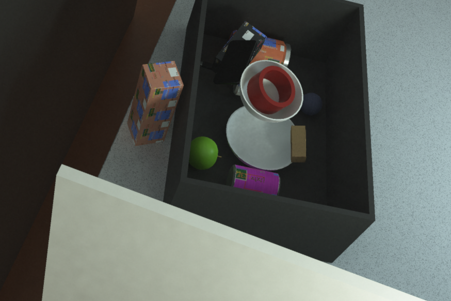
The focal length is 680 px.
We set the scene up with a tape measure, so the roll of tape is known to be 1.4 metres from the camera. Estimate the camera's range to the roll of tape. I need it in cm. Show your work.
Distance ≈ 140.0 cm (as stated)
No estimate is needed, so the answer is 140.0 cm.
